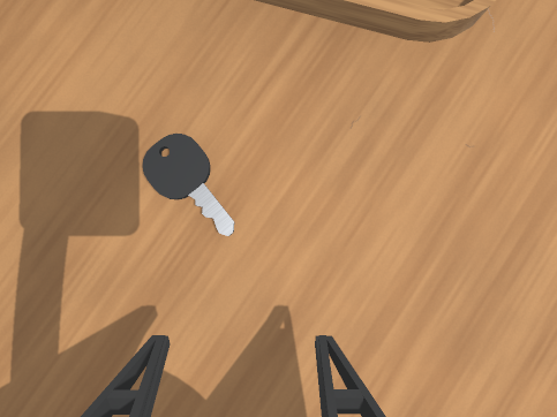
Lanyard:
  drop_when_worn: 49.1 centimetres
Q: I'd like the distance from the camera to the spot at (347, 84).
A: 16 centimetres.
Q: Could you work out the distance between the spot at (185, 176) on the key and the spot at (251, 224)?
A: 3.1 centimetres.
